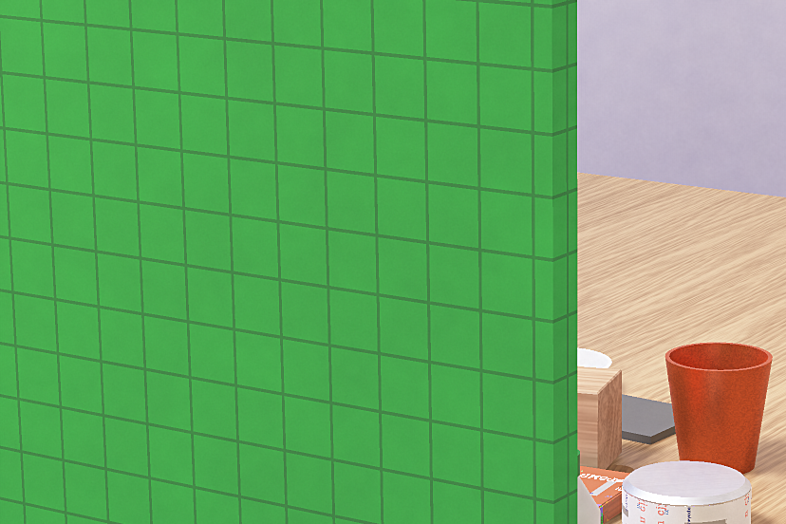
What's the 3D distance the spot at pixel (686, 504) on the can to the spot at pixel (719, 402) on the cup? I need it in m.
0.15 metres.

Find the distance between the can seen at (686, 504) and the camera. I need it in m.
1.83 metres.

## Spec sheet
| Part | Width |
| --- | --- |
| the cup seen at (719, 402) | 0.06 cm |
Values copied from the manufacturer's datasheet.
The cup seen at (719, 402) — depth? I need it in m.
1.97 metres.

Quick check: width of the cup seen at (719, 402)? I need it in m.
0.06 cm can't be right. It looks like about 0.06 metres.

